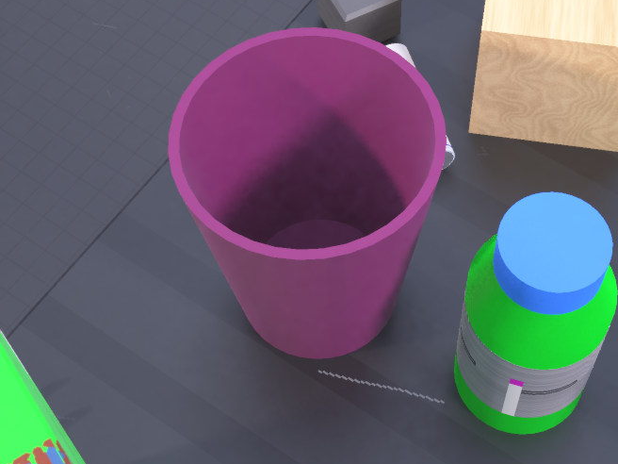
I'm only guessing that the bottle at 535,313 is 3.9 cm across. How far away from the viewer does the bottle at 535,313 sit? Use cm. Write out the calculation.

True span ≈ 4.0 cm
Edge pixels: (466, 285), (603, 339)
Span in the image = √((603 - 466)² + (339 - 285)²) = 147 px
Focal length ≈ 1190 px
Distance = focal length · true span / span in the image = 1190 · 4.0 / 147 = 32.4 cm
